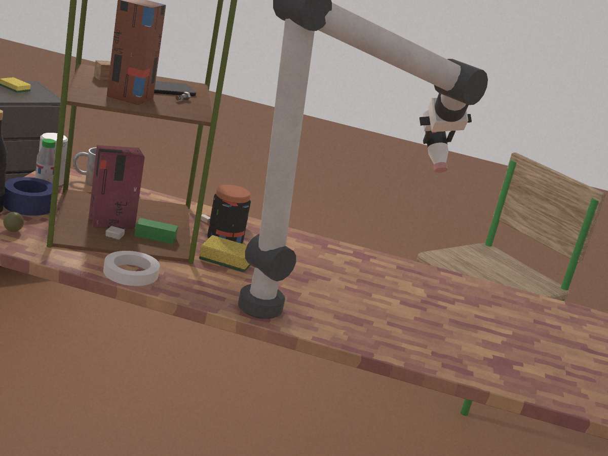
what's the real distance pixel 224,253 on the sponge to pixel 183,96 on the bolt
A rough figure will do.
about 0.4 m
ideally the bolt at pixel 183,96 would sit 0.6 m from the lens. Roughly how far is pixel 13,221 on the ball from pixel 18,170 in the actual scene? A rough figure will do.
about 1.6 m
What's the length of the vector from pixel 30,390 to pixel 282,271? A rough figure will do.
about 1.4 m
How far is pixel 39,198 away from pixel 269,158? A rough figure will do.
about 0.6 m
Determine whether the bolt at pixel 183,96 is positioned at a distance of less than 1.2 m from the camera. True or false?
false
